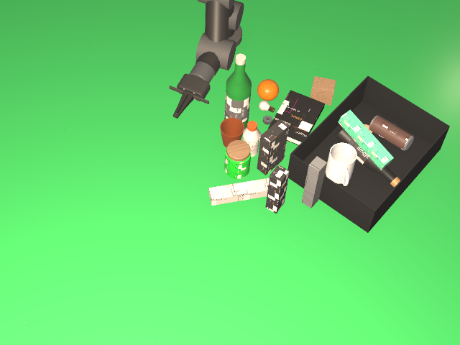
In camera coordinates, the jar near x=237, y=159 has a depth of 2.49 m.
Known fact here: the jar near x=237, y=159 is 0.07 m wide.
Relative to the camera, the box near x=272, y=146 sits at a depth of 2.35 m.
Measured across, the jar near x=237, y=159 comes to 0.07 m.
